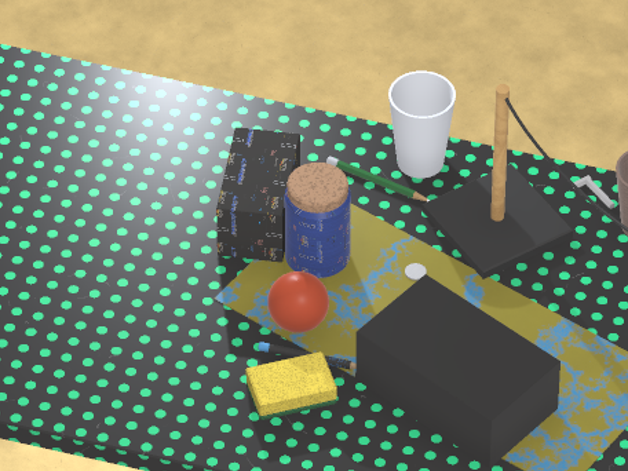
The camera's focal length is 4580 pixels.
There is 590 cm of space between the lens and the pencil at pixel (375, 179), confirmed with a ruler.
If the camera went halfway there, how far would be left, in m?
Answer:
Going by the figure you gave, it's 2.95 m.
